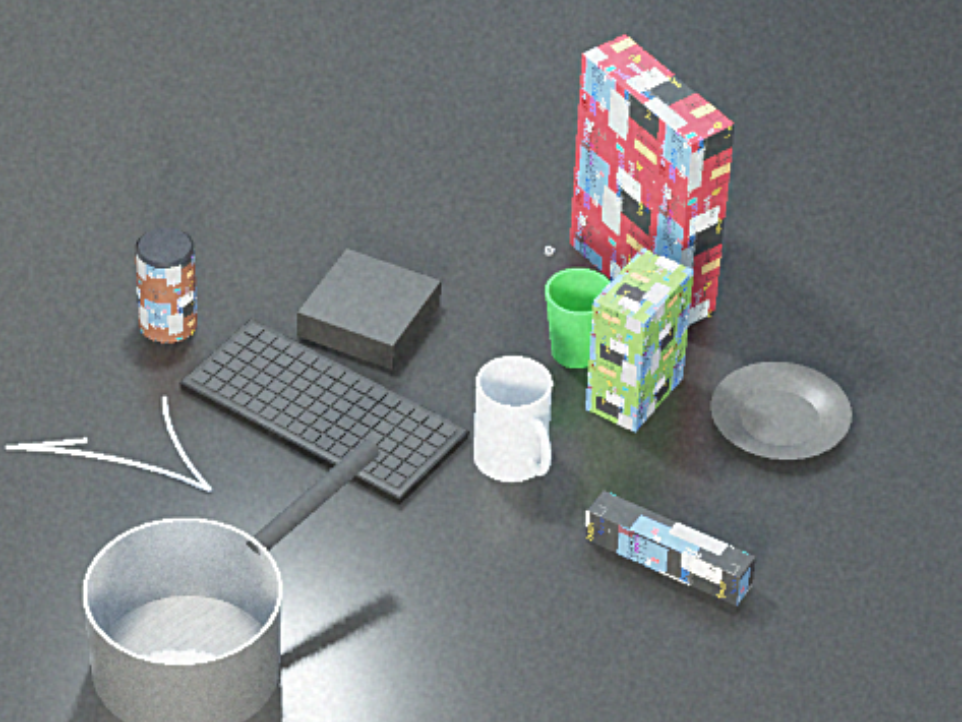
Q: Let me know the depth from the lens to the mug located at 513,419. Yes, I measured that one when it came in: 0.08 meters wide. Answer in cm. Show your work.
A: Actual size ≈ 8.0 cm (from the question)
Opposite edges: (476, 418), (548, 418)
Apparent size = 548 - 476 = 72 px
Focal length ≈ 3490 px
Distance = focal length × actual size / apparent size = 3490 × 8.0 / 72 = 387.8 cm
